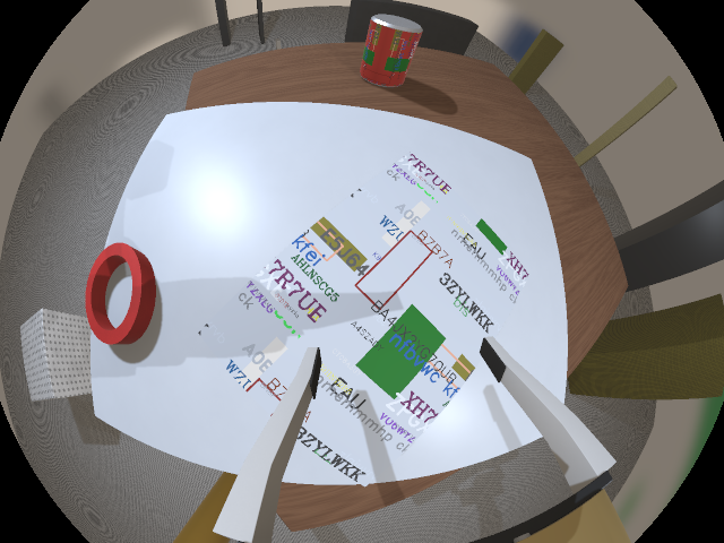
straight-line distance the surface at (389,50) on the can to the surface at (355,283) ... 31cm.
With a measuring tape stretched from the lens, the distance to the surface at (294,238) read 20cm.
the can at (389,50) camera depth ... 21cm.
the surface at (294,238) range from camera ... 20cm.
